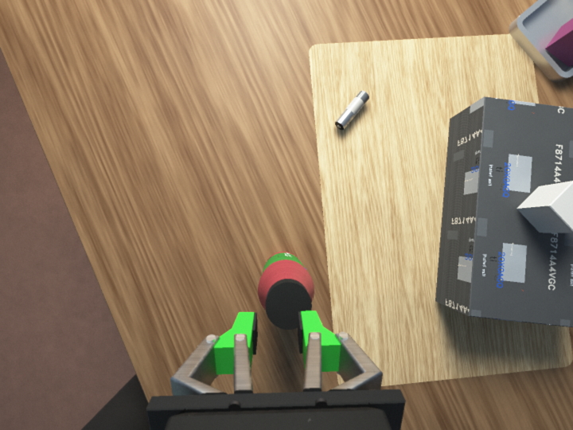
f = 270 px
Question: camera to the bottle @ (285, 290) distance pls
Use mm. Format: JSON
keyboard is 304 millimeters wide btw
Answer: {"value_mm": 172}

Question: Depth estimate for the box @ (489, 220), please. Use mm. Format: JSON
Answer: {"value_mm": 270}

